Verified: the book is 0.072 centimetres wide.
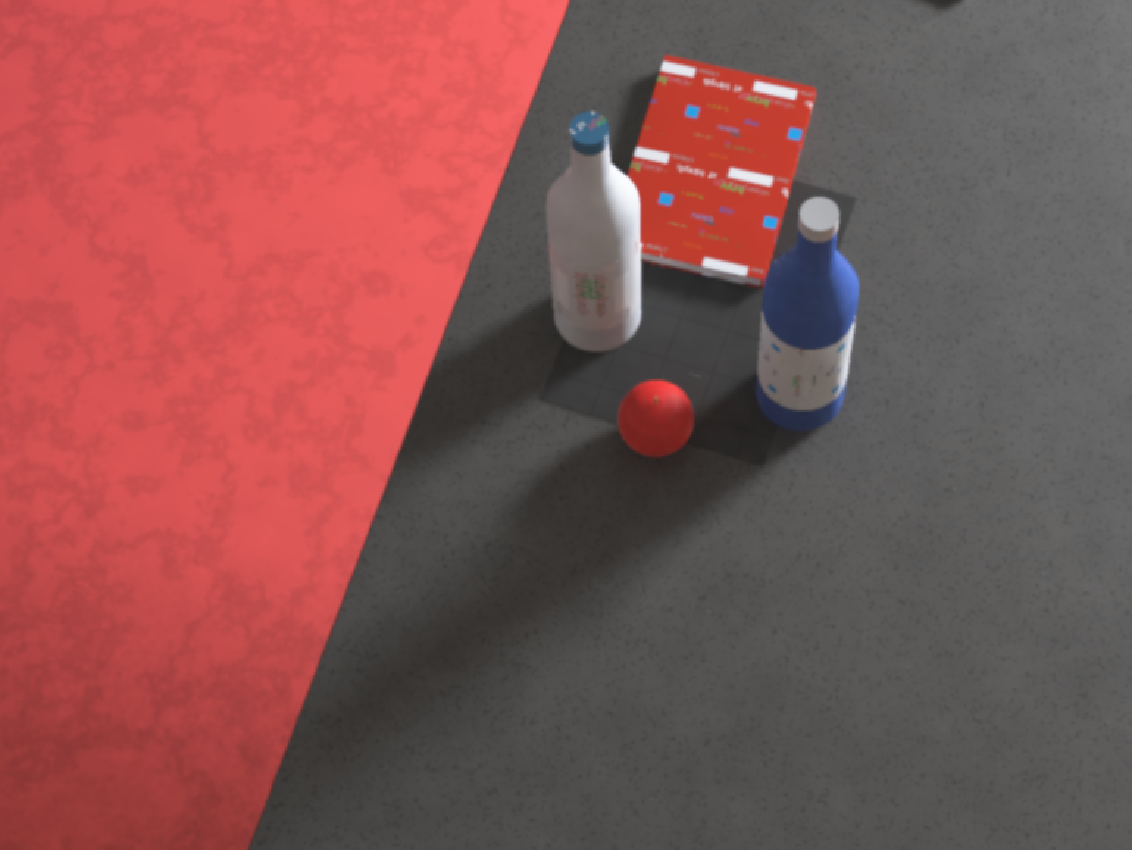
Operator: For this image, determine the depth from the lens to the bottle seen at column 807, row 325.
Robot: About 200 centimetres
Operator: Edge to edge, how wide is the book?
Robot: It looks closer to 14 centimetres, so I'd double-check that 0.072 centimetres.
